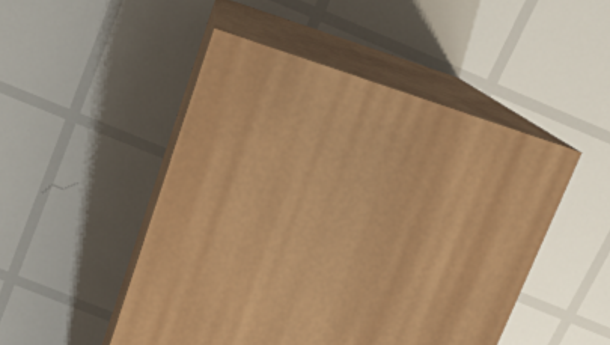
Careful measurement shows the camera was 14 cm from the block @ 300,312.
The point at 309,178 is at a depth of 13.6 cm.
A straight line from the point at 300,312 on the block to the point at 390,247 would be 1.5 cm long.
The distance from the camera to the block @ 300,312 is 14 cm.
